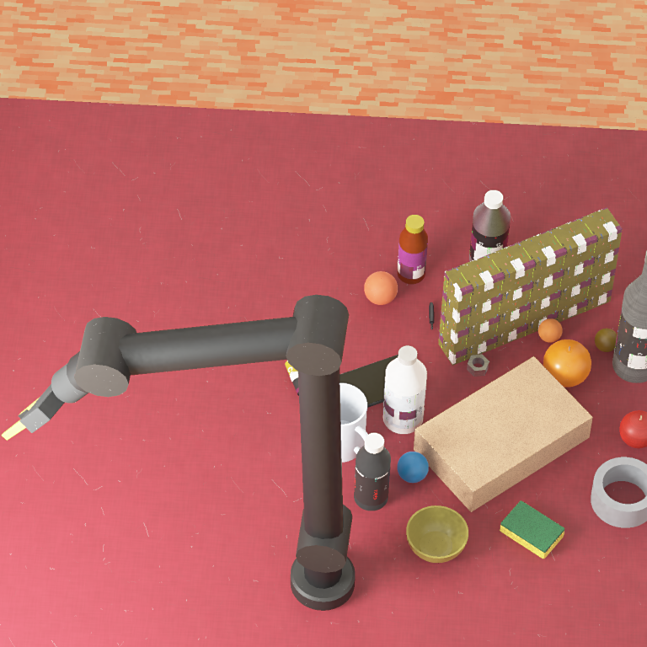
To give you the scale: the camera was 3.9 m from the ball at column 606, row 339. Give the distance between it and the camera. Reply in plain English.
The answer is 3.9 m.
